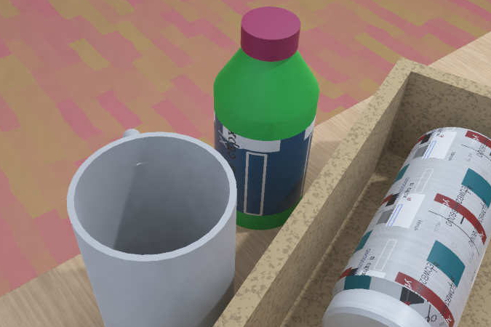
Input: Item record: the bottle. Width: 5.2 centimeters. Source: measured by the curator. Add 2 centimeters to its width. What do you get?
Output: 7.2 centimeters
